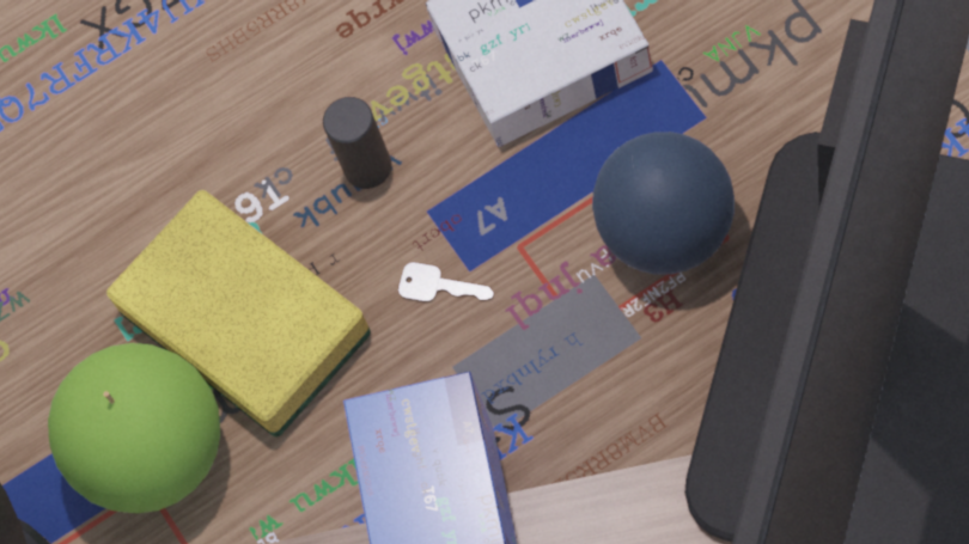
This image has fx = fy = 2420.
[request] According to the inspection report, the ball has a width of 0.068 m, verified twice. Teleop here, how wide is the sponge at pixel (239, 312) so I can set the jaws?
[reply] roughly 0.072 m
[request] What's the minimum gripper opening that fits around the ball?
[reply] 0.068 m
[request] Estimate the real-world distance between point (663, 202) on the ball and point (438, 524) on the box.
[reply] roughly 0.192 m
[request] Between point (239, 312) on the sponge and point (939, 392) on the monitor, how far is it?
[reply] roughly 0.346 m
